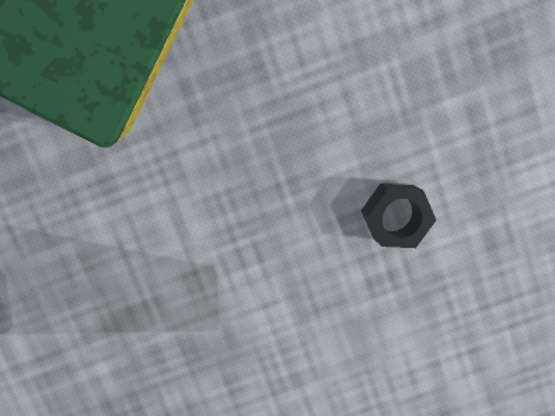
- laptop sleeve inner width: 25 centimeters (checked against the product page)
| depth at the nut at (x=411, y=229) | 18.3 centimeters. |
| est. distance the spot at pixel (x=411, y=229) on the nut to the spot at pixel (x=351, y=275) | 2.1 centimeters. |
